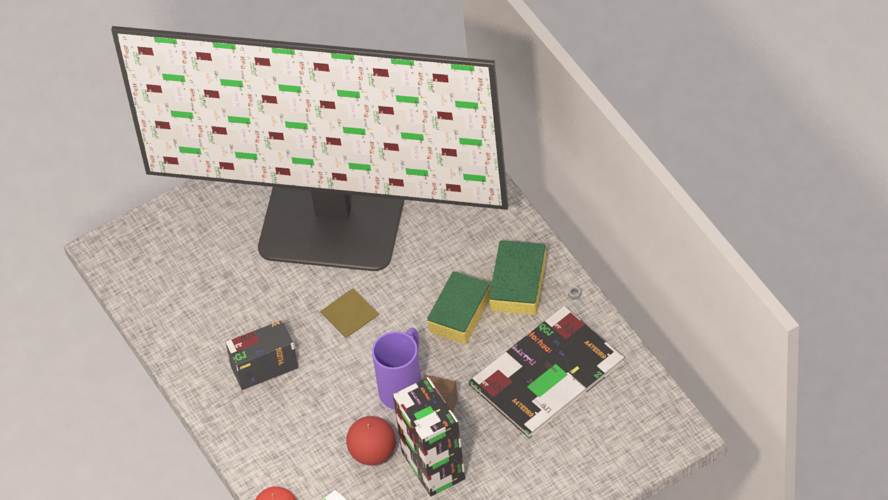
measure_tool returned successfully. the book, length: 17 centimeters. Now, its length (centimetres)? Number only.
17
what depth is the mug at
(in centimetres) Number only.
422
